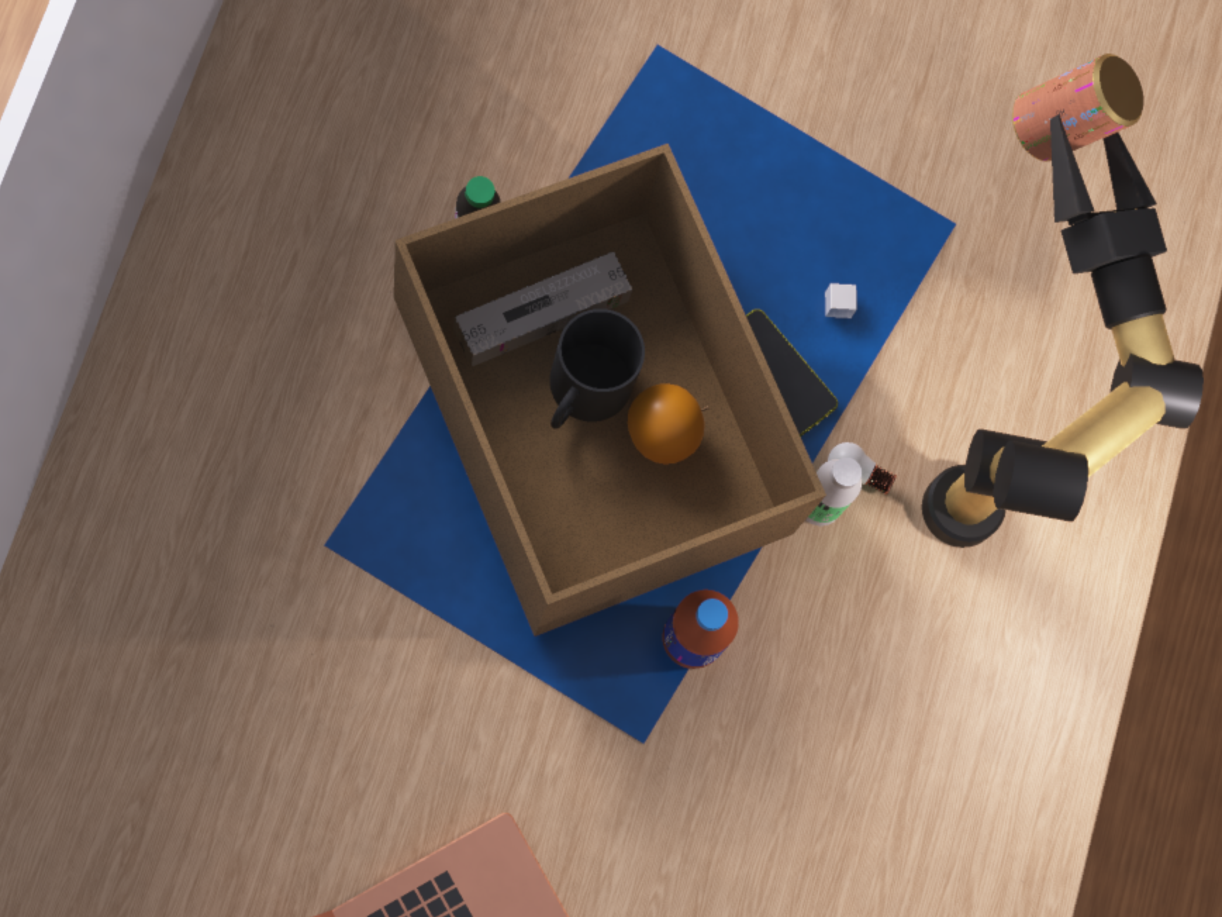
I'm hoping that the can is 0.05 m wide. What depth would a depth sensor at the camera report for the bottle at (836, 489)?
Close to 2.16 m.

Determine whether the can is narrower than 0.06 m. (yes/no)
no

